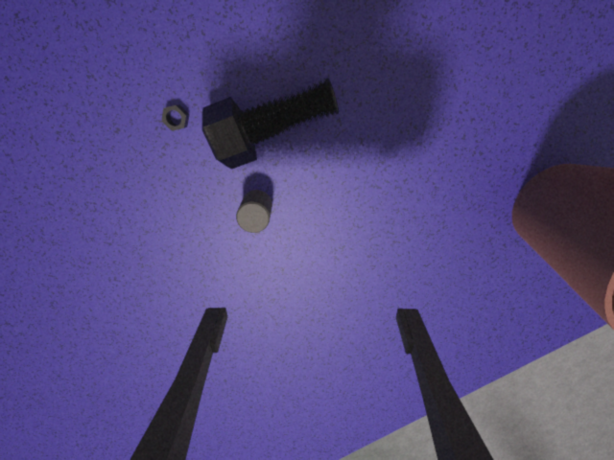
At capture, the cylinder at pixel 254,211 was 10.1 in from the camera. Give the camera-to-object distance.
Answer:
Depth: 10.1 in.
